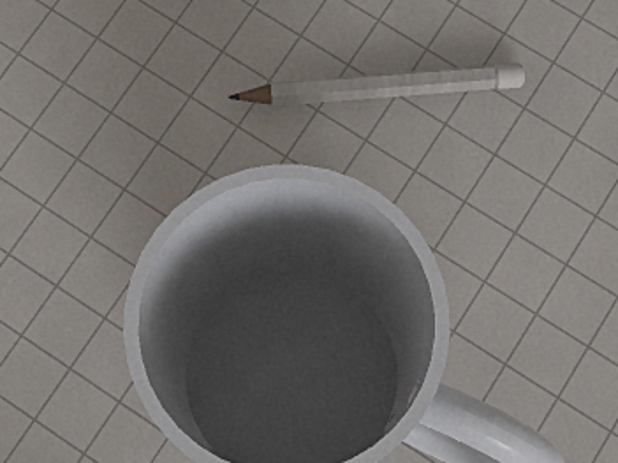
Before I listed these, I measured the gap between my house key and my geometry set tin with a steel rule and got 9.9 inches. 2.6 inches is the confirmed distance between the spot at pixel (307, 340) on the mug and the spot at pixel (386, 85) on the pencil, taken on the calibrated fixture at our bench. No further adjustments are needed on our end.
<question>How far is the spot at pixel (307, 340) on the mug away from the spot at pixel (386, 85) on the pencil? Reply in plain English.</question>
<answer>Straight-line distance, the spot at pixel (307, 340) on the mug to the spot at pixel (386, 85) on the pencil: 2.6 inches.</answer>
